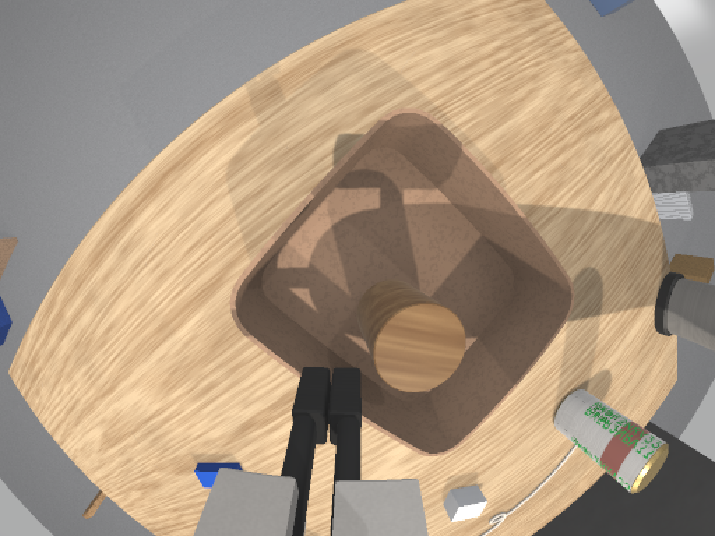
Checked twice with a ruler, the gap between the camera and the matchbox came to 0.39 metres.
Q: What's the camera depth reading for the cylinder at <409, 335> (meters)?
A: Roughly 0.142 metres.
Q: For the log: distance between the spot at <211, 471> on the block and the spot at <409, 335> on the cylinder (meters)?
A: Roughly 0.223 metres.
